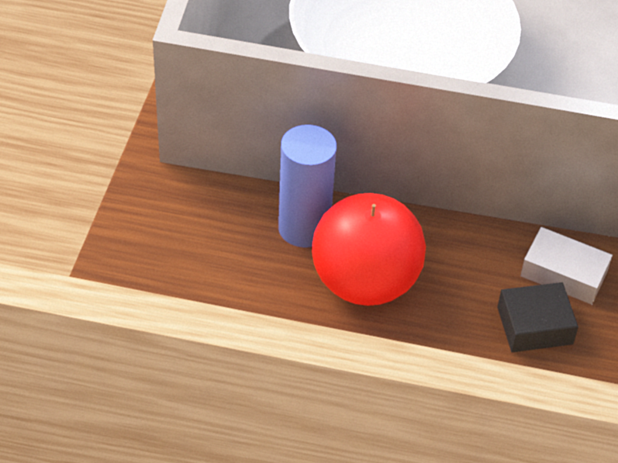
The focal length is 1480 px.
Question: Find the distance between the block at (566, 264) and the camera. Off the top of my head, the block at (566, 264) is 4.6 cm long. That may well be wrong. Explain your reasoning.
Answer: True span ≈ 5.7 cm
Endpoints: (528, 250), (603, 280)
Span in pixels = √((603 - 528)² + (280 - 250)²) = 81 px
Distance from the camera = focal length × true span / span in pixels = 1480 × 5.7 / 81 = 104.1 cm
